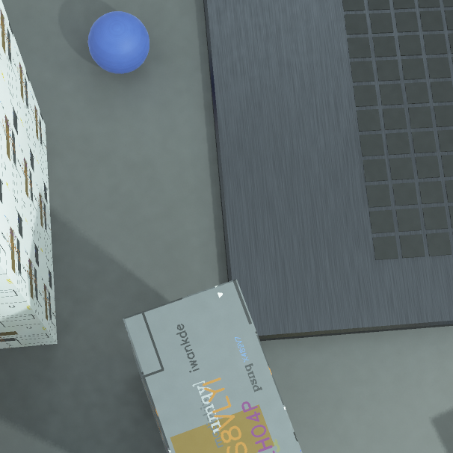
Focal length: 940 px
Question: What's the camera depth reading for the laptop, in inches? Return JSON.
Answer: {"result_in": 26.5}

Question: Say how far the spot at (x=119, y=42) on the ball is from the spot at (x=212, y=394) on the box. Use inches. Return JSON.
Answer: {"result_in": 11.7}

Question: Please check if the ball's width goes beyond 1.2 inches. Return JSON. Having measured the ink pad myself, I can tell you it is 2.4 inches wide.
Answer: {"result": true}

